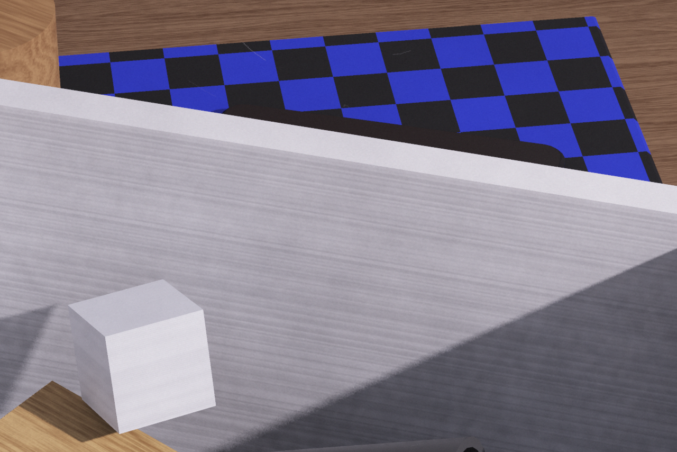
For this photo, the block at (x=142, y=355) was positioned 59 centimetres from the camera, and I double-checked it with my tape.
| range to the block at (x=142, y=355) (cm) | 59 |
